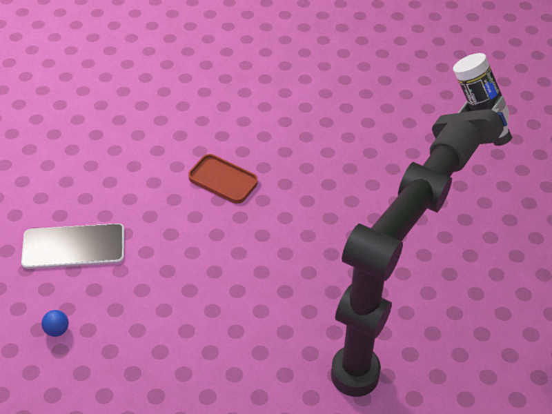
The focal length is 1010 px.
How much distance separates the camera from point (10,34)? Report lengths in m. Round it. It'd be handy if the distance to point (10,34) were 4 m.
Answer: Somewhere near 1.9 m.
